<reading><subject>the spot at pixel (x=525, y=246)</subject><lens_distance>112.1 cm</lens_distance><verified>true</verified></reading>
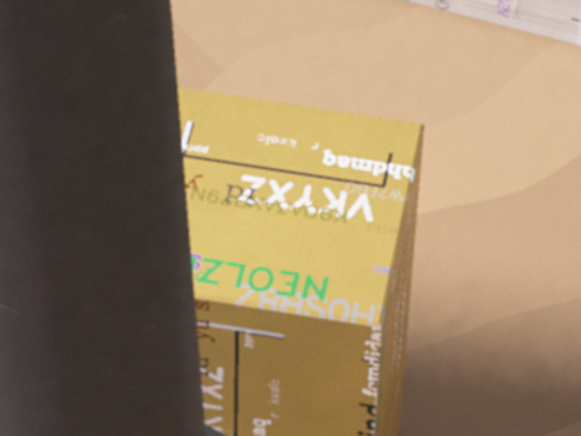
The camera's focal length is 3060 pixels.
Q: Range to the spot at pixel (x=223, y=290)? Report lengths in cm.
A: 90 cm
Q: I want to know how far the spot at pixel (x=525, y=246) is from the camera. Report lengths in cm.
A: 112.1 cm
